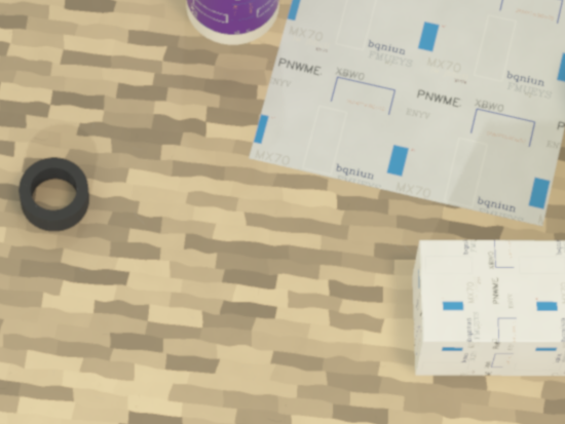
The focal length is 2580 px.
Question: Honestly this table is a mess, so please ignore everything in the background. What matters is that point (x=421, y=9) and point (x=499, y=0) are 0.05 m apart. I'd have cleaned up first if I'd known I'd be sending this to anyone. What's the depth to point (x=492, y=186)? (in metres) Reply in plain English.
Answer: The range from the camera to point (x=492, y=186) is 1.58 m.

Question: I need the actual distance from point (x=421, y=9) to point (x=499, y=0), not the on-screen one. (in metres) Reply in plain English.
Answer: The vector from point (x=421, y=9) to point (x=499, y=0) has a length of 0.05 m.

